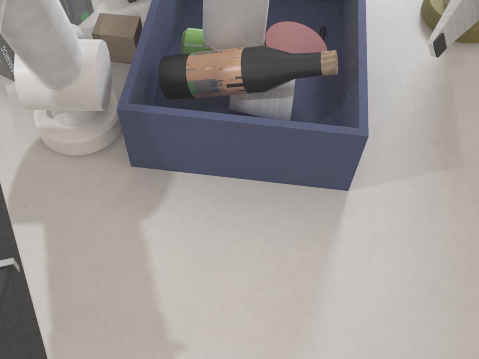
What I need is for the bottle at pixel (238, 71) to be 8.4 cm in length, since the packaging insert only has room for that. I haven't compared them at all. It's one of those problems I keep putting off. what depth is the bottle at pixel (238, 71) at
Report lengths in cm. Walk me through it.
Real size ≈ 23.5 cm
Endpoints: (158, 77), (338, 62)
Apparent size = √((338 - 158)² + (77 - 62)²) = 181 px
Focal length ≈ 530 px
Distance from the camera = focal length · real size / apparent size = 530 · 23.5 / 181 = 68.8 cm
